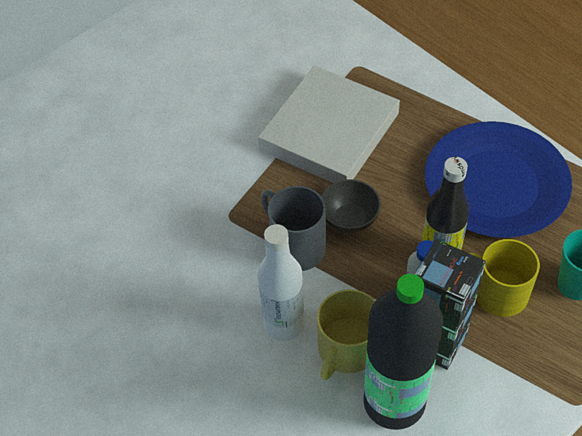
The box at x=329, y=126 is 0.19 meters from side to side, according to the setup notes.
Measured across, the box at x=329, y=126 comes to 0.19 meters.
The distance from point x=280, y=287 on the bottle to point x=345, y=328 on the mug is 0.19 meters.
